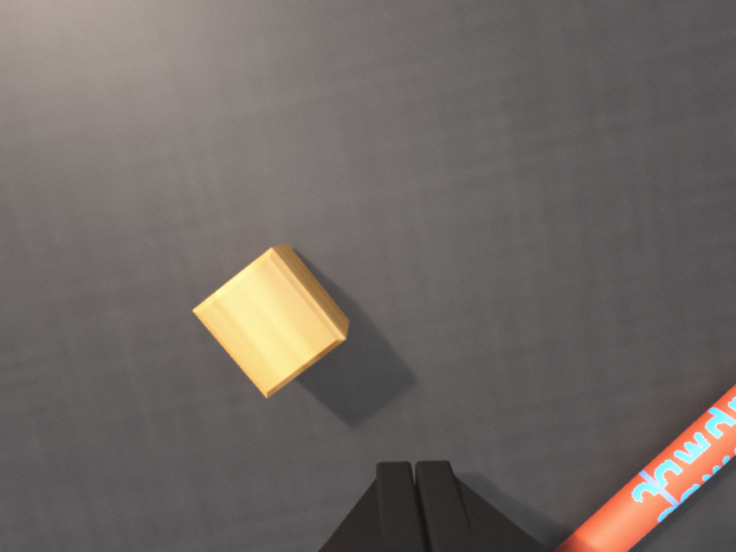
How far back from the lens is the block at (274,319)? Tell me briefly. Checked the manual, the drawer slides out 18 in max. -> The depth is 3.2 in.
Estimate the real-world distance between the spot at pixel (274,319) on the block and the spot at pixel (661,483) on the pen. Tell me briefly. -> That's roughly 3.9 in.
